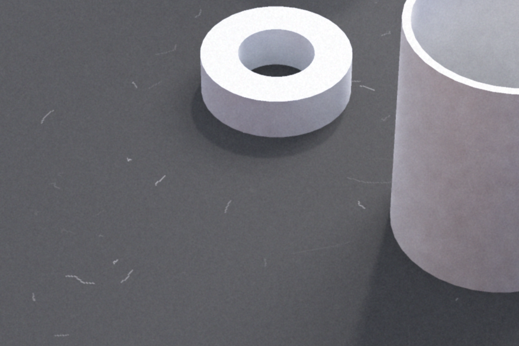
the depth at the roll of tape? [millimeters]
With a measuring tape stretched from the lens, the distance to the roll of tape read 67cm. 670 mm from the camera.
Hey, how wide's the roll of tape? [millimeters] 53 mm
